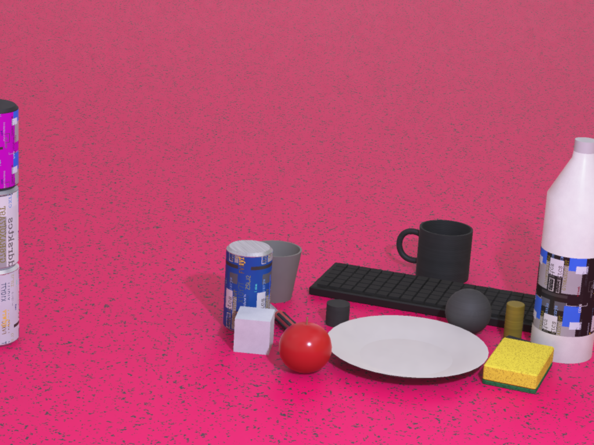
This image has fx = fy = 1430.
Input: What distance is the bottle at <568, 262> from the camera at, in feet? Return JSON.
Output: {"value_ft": 6.4}
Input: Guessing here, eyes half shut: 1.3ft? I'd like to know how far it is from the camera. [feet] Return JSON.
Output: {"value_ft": 6.4}
